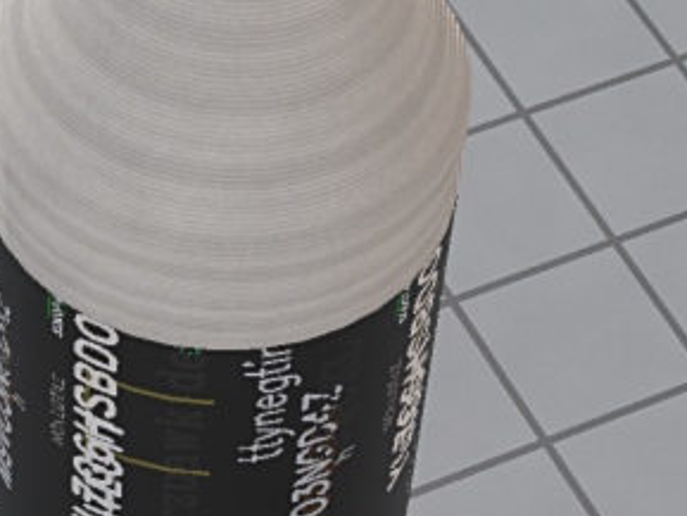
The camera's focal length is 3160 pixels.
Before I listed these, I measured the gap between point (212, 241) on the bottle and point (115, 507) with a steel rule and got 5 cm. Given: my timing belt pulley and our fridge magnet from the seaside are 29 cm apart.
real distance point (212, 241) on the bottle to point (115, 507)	5 cm.
